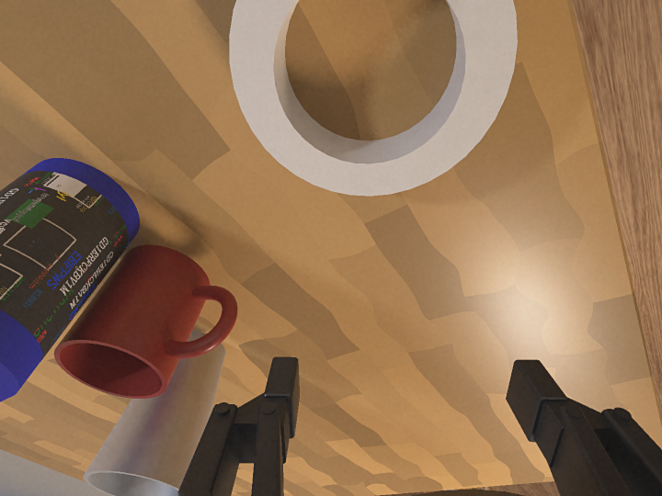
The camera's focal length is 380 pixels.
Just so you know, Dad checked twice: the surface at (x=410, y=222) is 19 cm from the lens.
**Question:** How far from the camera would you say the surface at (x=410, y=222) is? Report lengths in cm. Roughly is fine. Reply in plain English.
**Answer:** The camera is separated from the surface at (x=410, y=222) by 19 cm.

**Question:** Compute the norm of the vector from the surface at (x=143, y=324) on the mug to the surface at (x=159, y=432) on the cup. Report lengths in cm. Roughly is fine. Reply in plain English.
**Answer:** Straight-line distance, the surface at (x=143, y=324) on the mug to the surface at (x=159, y=432) on the cup: 8 cm.

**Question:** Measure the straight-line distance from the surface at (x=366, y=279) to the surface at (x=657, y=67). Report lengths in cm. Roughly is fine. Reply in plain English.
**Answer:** Straight-line distance, the surface at (x=366, y=279) to the surface at (x=657, y=67): 97 cm.

